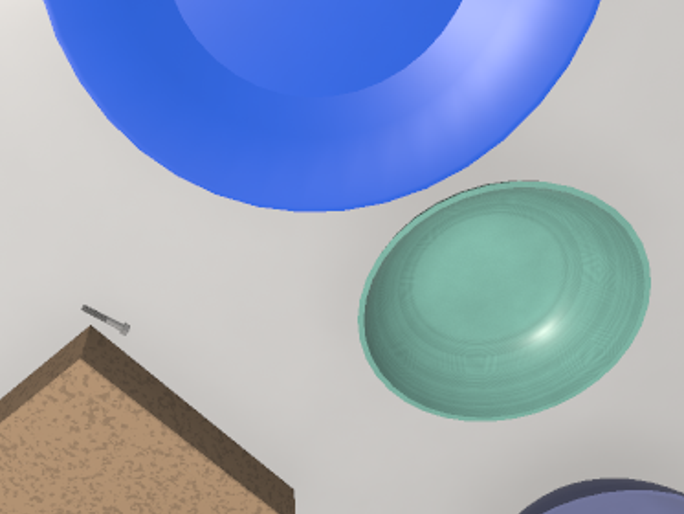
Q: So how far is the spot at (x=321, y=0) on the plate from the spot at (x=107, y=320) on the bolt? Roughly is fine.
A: 0.2 metres
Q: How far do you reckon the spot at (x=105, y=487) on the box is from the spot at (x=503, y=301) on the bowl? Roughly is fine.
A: 0.25 metres
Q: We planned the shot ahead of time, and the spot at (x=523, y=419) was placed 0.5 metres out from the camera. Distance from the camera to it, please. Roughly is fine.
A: 0.5 metres
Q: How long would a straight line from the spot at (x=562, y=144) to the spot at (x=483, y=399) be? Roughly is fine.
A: 0.14 metres
